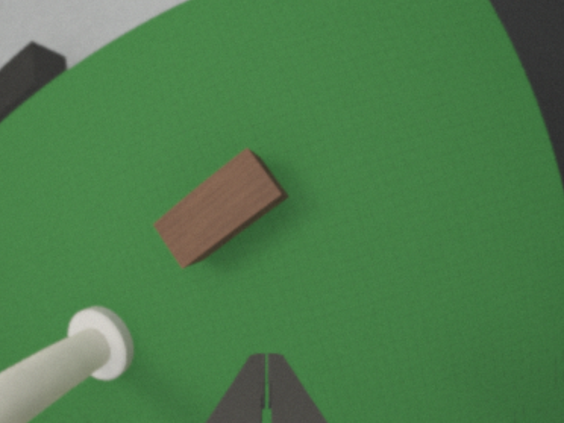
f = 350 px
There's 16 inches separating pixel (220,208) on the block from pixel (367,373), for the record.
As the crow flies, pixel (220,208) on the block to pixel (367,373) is 16 inches.
